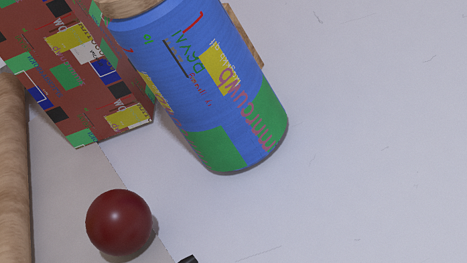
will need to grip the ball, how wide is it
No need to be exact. It's about 4 cm across.
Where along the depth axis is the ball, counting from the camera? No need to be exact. Maybe 49 cm.
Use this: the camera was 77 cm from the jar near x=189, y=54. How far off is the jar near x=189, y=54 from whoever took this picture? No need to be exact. Using the given value, 77 cm.
